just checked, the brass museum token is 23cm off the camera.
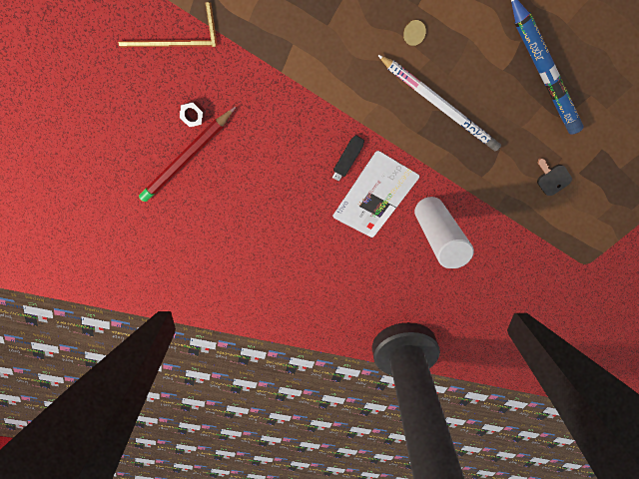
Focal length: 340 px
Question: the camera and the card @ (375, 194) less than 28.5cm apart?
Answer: nope

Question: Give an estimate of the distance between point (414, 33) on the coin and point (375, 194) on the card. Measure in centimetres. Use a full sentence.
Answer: From point (414, 33) on the coin to point (375, 194) on the card it is 14.7cm.

